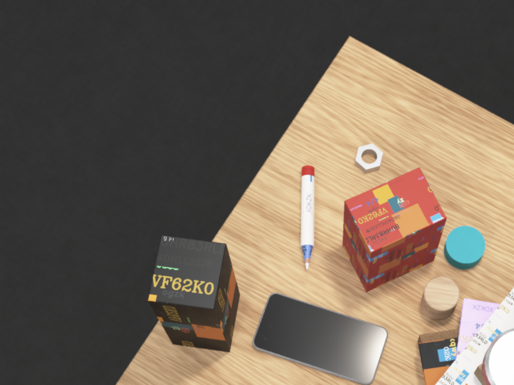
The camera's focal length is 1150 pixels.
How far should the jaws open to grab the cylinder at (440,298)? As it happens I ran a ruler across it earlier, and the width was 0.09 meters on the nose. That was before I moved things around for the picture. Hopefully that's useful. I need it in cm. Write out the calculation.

Physical size = 9.0 cm (from the question)
No estimate is needed, so the answer is 9.0 cm.
